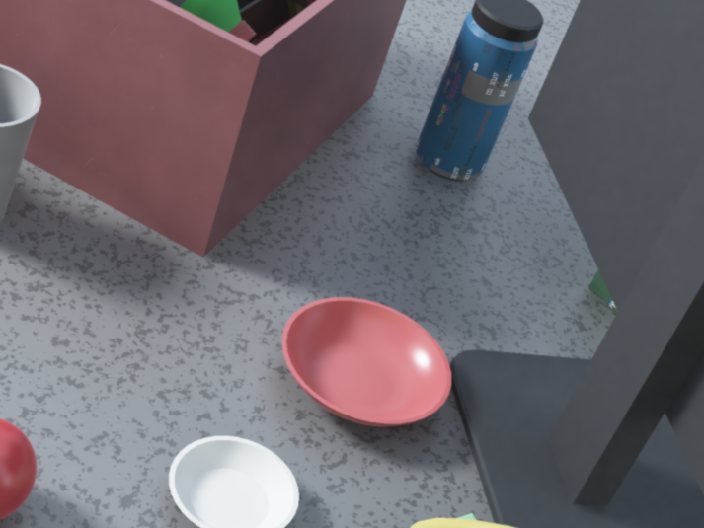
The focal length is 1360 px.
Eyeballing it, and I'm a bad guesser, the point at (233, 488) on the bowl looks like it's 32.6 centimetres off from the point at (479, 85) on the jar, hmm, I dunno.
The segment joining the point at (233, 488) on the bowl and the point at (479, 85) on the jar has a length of 41.4 centimetres.
